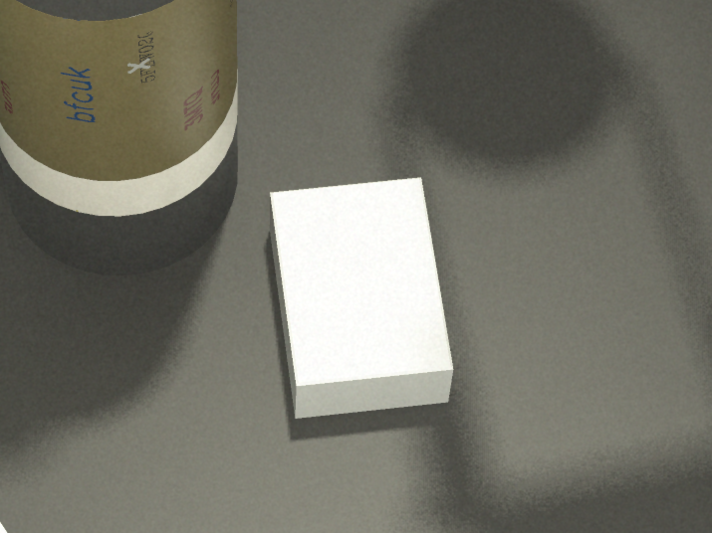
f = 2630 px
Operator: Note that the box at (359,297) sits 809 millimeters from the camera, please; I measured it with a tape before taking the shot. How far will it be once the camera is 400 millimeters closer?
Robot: 409 millimeters
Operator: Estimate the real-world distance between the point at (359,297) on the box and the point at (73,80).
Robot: around 126 millimeters
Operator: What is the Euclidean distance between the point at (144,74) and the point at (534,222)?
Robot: around 171 millimeters
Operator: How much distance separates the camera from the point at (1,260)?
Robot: around 840 millimeters
